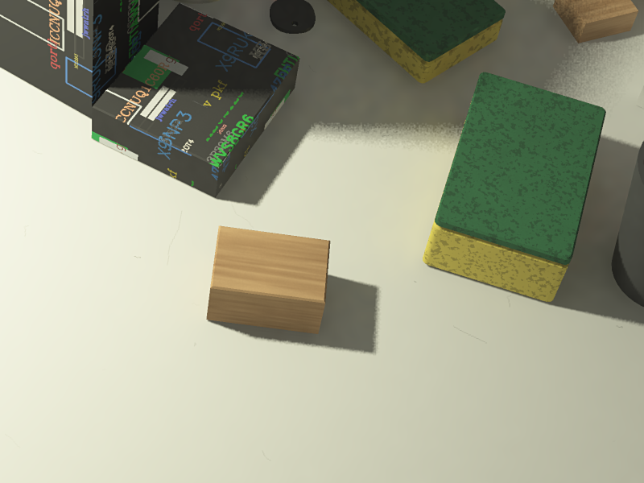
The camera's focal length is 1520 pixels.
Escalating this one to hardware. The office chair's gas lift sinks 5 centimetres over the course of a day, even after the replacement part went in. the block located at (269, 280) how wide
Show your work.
Depth ~ 73.9 cm
Opposite edges: (213, 272), (326, 287)
Size in the image = sqrt((326 - 213)**2 + (287 - 272)**2) = 114 px
Actual size = depth * size in the image / focal length = 73.9 * 114 / 1520 = 5.5 cm
